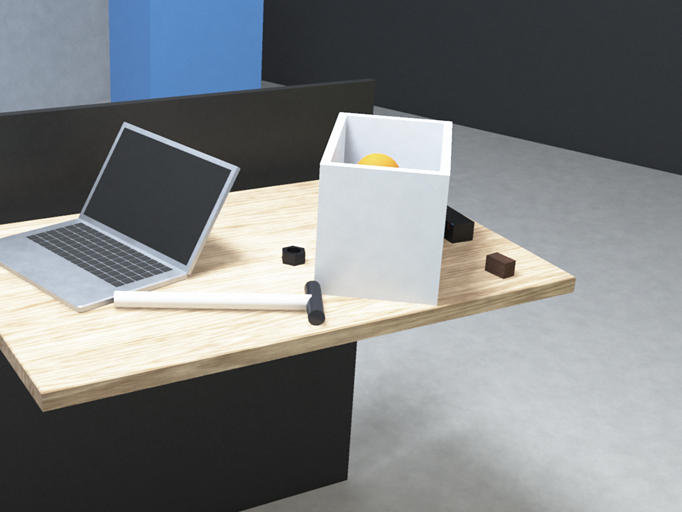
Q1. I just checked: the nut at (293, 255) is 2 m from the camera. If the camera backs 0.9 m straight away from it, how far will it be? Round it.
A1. 2.9 m

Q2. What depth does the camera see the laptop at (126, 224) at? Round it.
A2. 2 m

